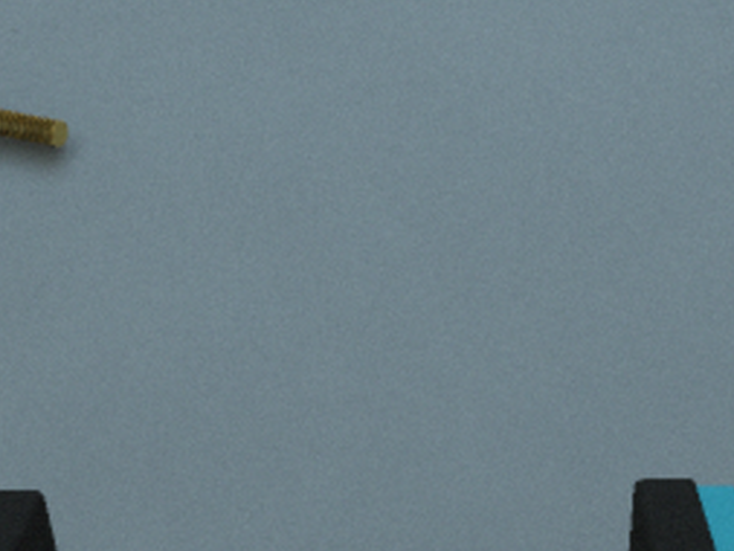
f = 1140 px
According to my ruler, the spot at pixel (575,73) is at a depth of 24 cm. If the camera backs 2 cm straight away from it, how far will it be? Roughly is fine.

26 cm

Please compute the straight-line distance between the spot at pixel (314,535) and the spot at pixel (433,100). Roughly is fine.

10 cm

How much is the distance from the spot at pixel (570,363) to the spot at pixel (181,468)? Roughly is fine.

7 cm

